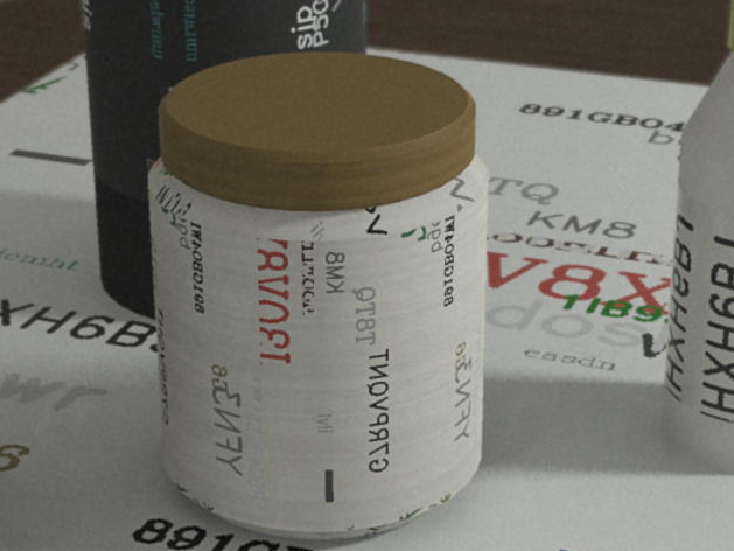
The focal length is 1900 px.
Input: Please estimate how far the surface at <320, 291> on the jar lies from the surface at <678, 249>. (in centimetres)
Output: 11.1 cm
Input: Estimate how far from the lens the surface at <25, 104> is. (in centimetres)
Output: 78.3 cm
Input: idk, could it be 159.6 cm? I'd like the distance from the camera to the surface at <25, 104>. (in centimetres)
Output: 78.3 cm
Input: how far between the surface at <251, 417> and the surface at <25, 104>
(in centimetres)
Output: 35.5 cm
